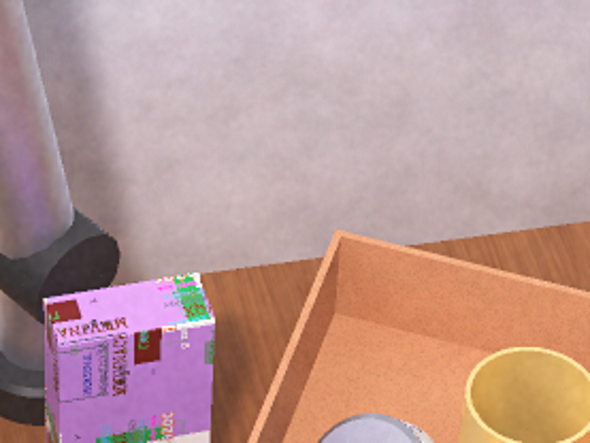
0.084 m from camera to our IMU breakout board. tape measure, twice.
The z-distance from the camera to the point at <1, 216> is 1.8 m.
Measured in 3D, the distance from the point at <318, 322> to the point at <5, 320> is 0.2 m.
